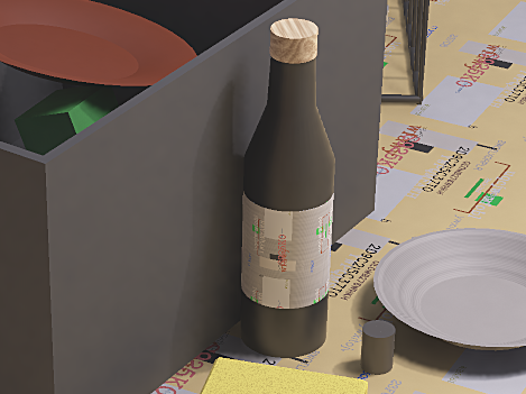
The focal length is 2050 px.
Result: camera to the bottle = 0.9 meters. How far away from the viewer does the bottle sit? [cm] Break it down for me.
Distance from the camera ≈ 90.0 cm (from the question)
So the depth is 90.0 cm.
